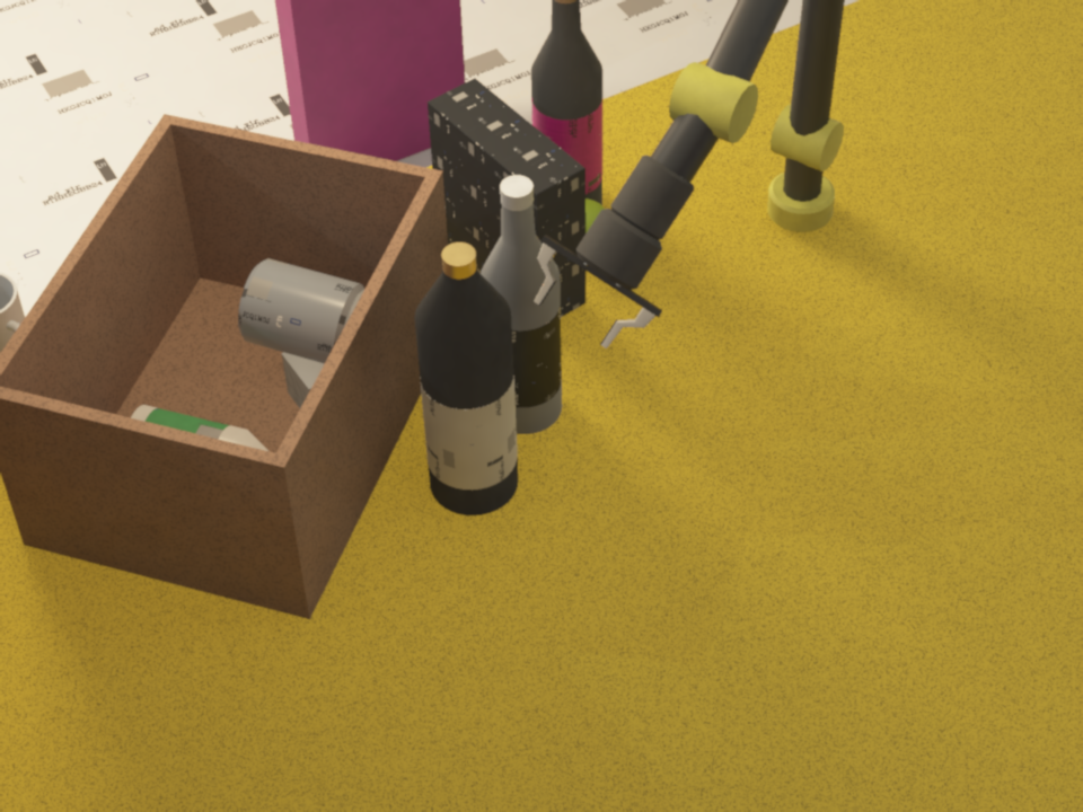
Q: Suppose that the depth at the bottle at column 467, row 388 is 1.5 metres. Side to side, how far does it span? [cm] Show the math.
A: Distance ≈ 150.0 cm (given)
Endpoints: (420, 381), (513, 376)
Size in the image = √((513 - 420)² + (381 - 376)²) = 93 px
Focal length ≈ 2120 px
Real size = distance × size in the image / focal length = 150.0 × 93 / 2120 = 6.6 cm
